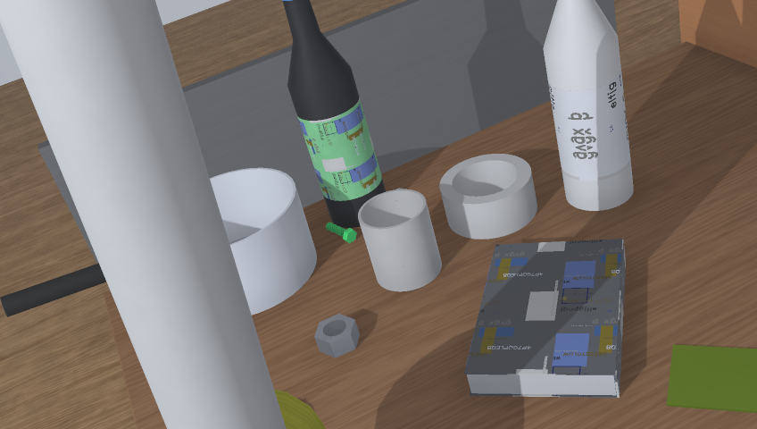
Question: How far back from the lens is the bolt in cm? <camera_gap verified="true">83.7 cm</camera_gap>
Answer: 83.7 cm

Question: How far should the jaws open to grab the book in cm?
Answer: 10.6 cm

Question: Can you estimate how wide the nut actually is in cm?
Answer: 3.5 cm

